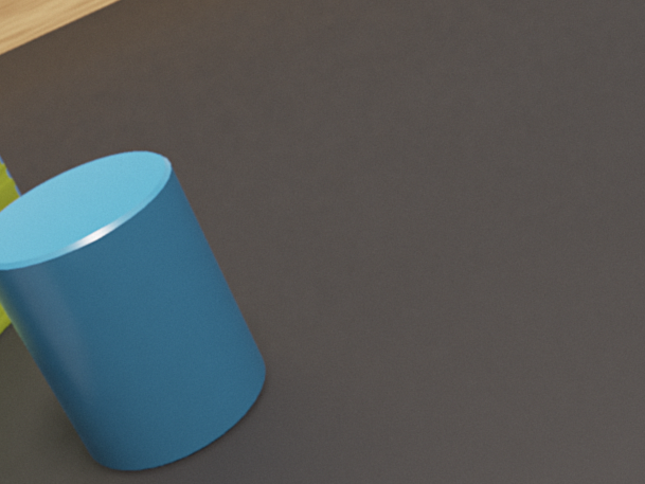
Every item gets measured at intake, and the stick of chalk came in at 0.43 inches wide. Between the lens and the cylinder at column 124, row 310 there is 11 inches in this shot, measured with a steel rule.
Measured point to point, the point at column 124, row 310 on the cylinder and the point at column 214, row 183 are 8 inches apart.
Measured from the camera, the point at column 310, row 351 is 13 inches away.
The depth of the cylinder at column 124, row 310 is 11 inches.
